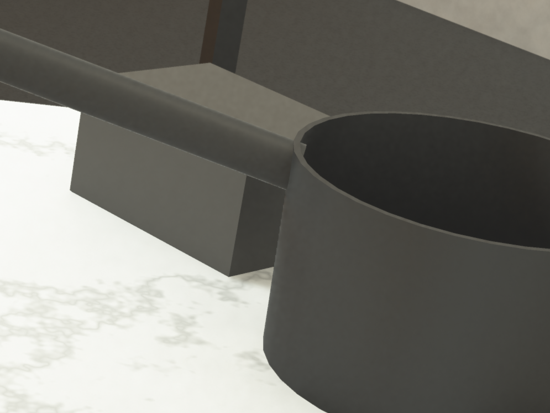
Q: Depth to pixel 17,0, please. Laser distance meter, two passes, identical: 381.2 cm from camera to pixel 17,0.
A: 381.2 cm
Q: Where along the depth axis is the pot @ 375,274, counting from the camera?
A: 76.6 cm
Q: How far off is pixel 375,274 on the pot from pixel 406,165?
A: 14.9 cm
